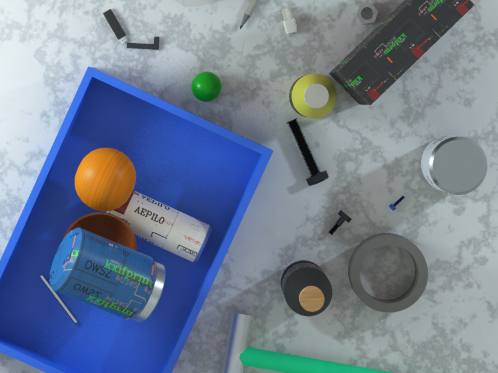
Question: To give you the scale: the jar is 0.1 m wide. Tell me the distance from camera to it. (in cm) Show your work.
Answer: True size: about 10.0 cm (given)
Edges: (95, 307), (120, 244)
Size in the image = sqrt((120 - 95)^2 + (307 - 244)^2) = 68 px
Focal length: about 2150 px
Distance = focal length * true size / size in the image = 2150 * 10.0 / 68 = 316.2 cm
